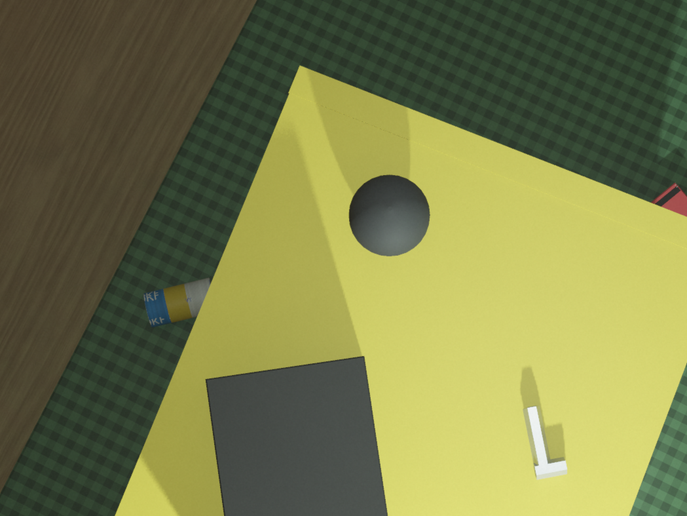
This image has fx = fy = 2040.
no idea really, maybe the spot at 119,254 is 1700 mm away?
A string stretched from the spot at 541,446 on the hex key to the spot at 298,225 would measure 180 mm.
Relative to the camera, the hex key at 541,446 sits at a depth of 1104 mm.
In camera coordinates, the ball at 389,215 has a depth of 1086 mm.
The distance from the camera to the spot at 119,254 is 2139 mm.
